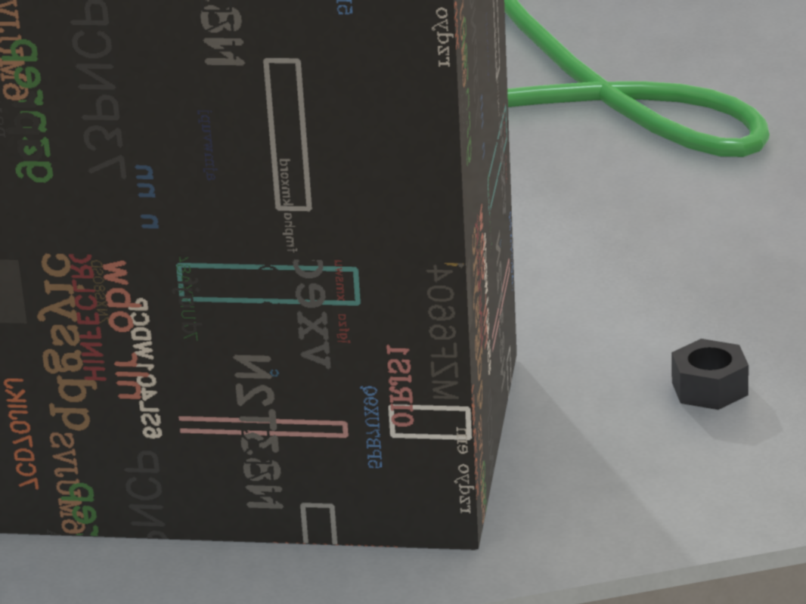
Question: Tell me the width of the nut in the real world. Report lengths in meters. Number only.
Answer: 0.014

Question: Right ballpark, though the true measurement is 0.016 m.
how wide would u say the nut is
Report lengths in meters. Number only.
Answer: 0.016

